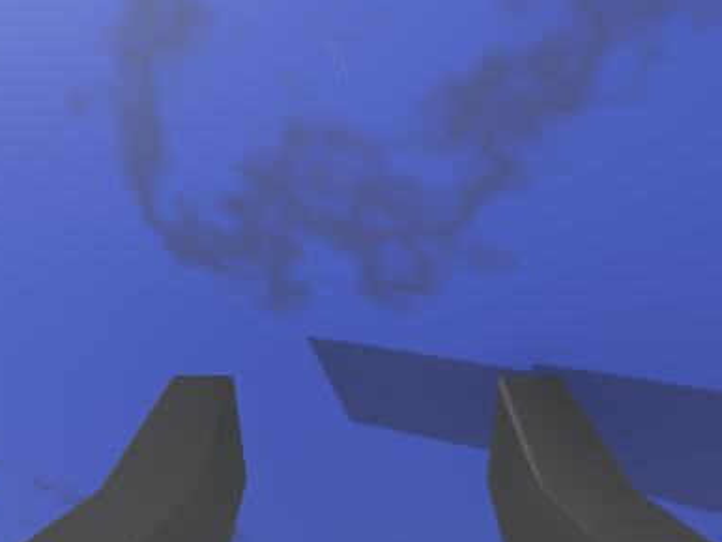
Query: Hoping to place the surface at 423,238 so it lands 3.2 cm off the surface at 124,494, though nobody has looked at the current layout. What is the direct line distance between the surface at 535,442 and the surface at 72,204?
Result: The distance is about 7.9 cm.
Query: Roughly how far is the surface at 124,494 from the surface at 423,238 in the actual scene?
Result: Around 5 cm, point to point.
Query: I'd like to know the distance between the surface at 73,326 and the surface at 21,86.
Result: Estimated: 5.4 cm.
